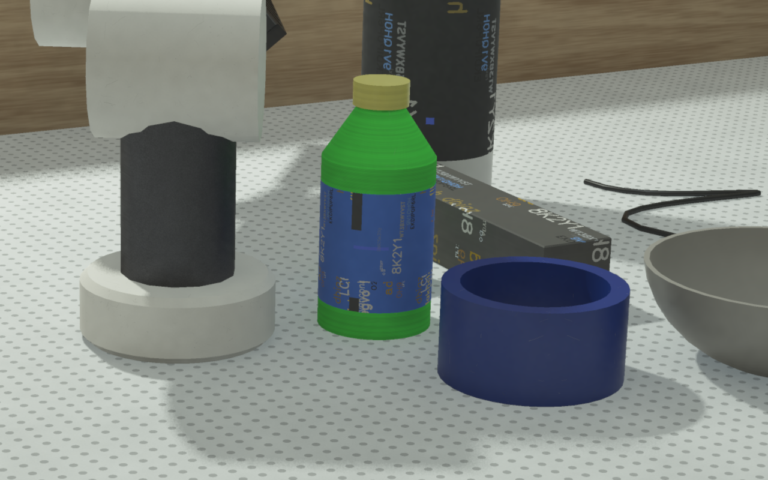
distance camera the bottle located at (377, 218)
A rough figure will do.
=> Around 42in
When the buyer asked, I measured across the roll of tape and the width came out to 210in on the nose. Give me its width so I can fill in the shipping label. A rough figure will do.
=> 210in can't be right. It looks like about 4in.
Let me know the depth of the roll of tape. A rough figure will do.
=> Around 39in
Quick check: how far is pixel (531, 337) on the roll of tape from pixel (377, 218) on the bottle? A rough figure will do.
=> Around 5in
